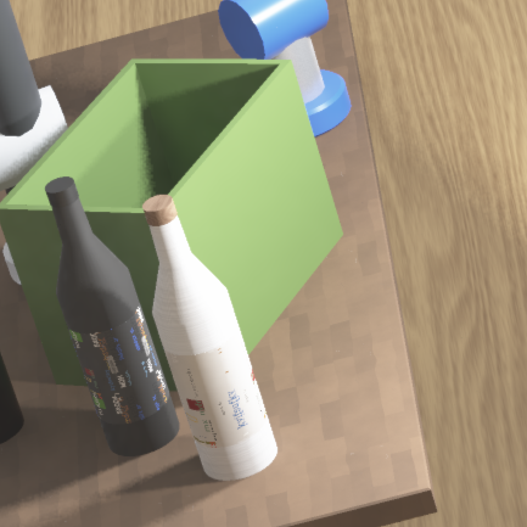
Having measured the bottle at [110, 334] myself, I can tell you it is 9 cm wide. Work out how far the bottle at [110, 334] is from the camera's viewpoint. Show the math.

Real size ≈ 9.0 cm (given)
Endpoints: (68, 327), (138, 303)
Size in pixels = √((138 - 68)² + (327 - 303)²) = 74 px
Focal length ≈ 3760 px
Depth = focal length · real size / size in pixels = 3760 · 9.0 / 74 = 457.3 cm
